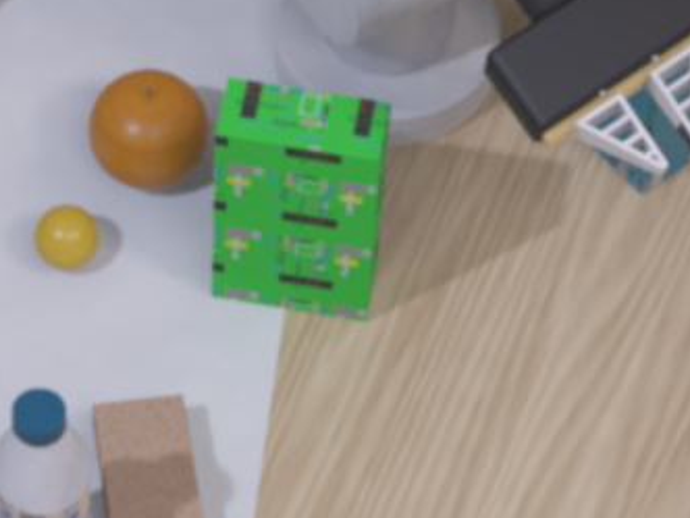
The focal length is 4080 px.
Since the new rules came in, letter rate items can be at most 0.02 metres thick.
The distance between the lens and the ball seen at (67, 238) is 2.4 metres.
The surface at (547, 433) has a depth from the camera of 2.4 metres.
